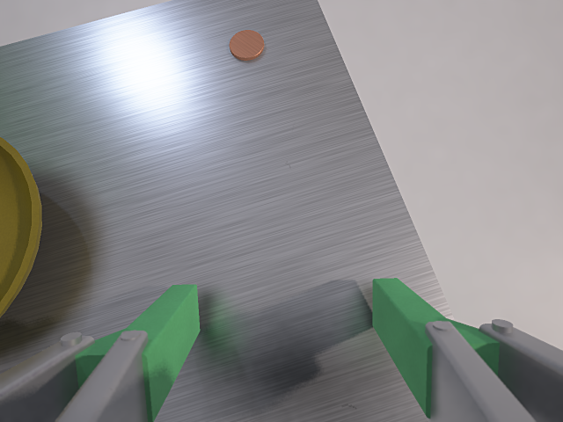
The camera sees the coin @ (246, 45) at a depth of 18 cm.
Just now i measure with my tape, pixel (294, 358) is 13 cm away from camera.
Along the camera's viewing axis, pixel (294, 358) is 13 cm out.
